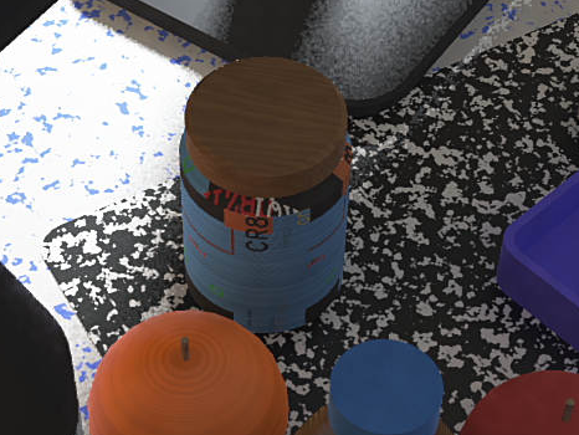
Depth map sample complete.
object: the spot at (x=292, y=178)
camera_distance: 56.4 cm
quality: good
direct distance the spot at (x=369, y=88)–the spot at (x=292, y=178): 15.1 cm.
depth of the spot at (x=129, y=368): 55.1 cm.
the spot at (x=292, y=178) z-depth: 56.4 cm.
